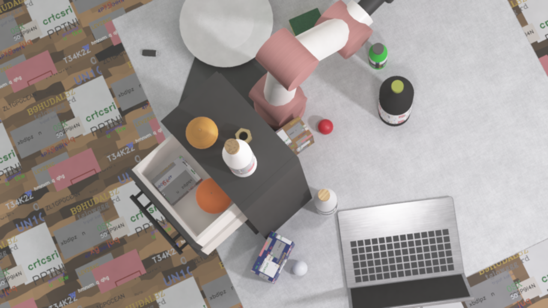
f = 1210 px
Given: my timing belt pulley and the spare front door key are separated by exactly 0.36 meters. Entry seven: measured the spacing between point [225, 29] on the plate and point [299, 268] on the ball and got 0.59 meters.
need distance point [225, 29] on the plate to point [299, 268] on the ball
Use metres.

0.59 meters

